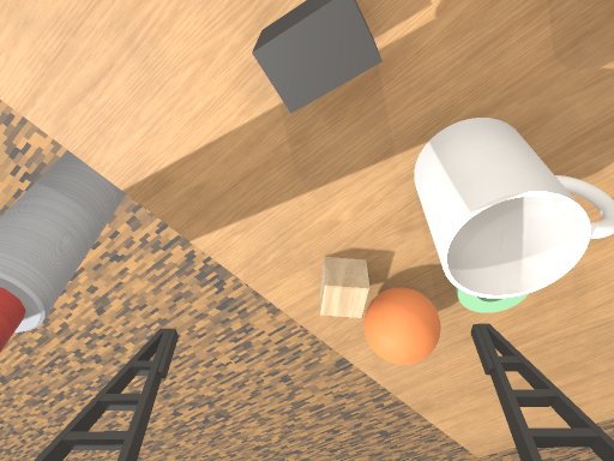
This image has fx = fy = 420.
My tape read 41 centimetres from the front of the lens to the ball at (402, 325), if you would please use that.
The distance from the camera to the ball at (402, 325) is 41 centimetres.
